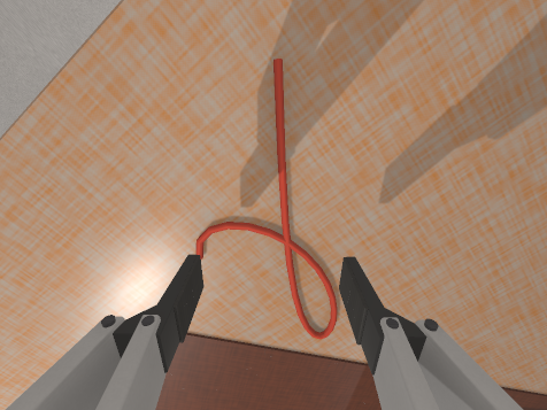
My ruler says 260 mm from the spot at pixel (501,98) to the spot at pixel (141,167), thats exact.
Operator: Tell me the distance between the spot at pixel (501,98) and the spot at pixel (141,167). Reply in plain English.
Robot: It's 260 mm, as stated.
